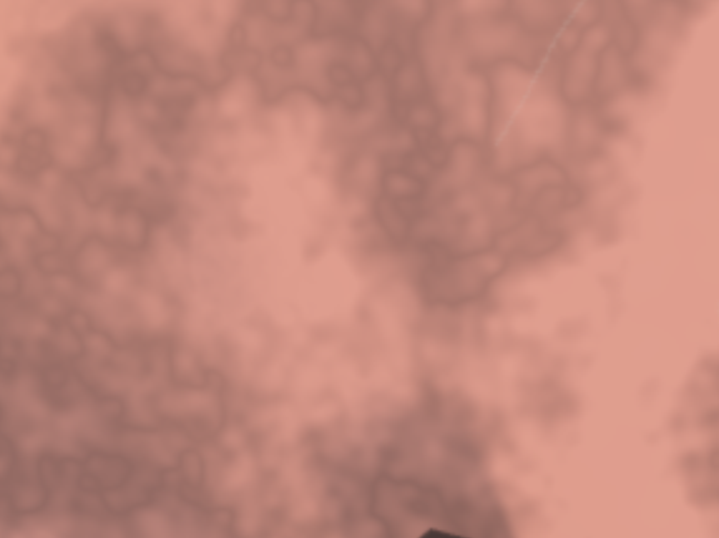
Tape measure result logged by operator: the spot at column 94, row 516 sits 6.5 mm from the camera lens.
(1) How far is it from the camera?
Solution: It looks closer to 125 mm, so I'd double-check that 6.5 mm.
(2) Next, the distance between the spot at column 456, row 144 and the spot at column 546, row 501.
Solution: roughly 43 mm
